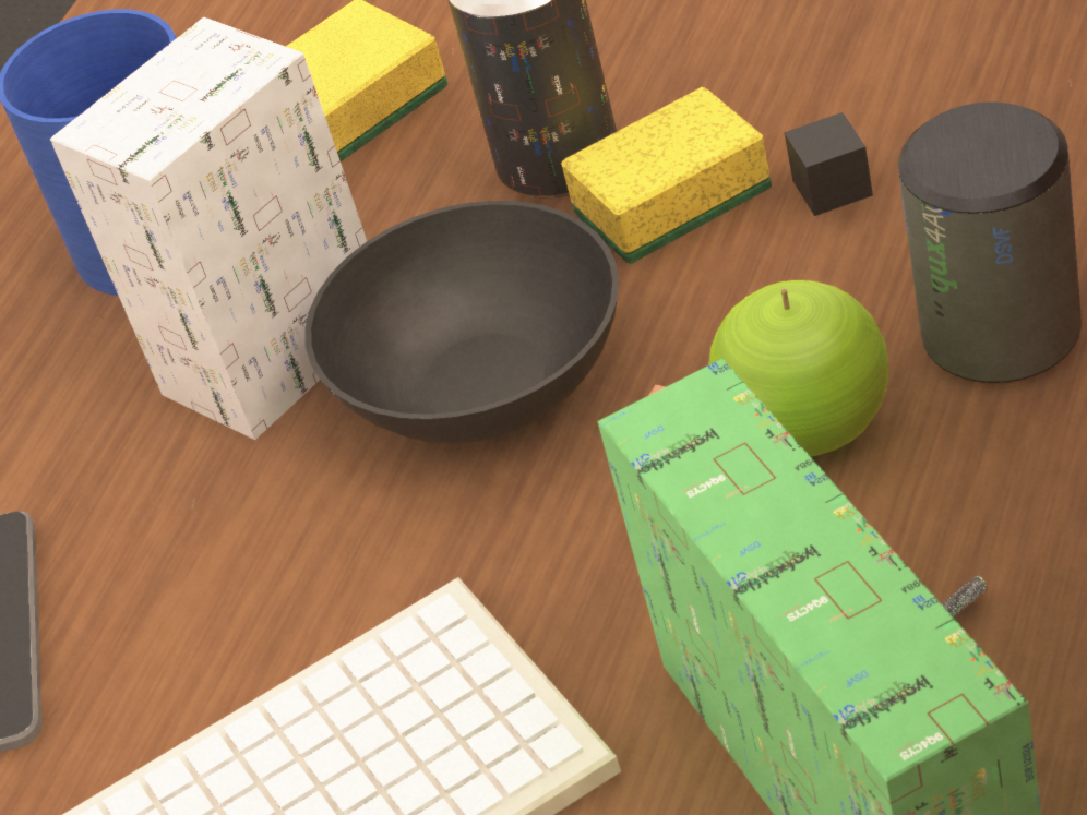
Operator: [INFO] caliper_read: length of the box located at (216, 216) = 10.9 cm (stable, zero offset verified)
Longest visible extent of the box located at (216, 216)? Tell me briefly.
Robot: It's 10.9 cm long.
